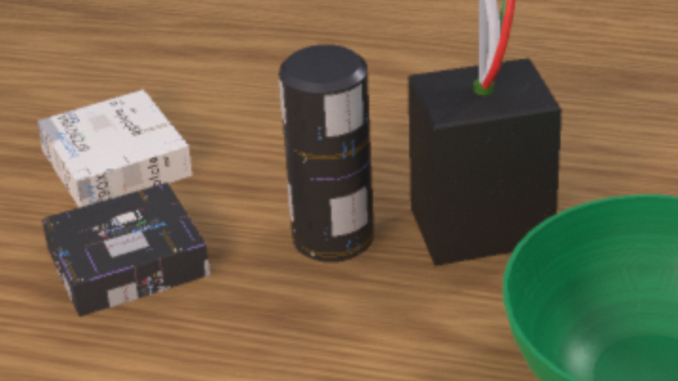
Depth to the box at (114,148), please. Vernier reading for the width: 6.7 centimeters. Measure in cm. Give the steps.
Actual size ~ 6.7 cm (your figure)
Edge pixels: (53, 166), (175, 130)
Size in pixels = sqrt((175 - 53)**2 + (166 - 130)**2) = 127 px
Focal length ~ 1400 px
Depth = focal length * actual size / size in pixels = 1400 * 6.7 / 127 = 73.9 cm
